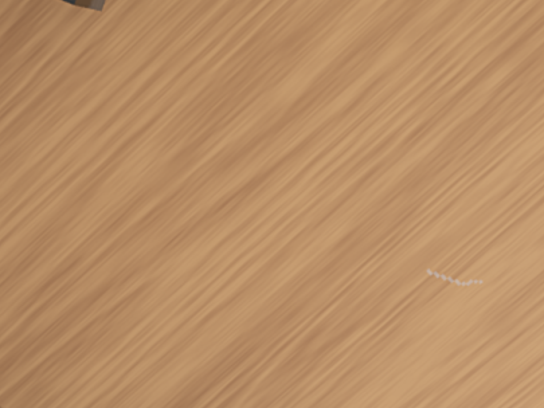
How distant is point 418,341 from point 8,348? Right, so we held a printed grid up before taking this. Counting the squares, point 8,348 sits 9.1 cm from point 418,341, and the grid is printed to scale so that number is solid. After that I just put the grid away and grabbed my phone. 9.1 cm
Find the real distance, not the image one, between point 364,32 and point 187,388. Around 8.7 cm
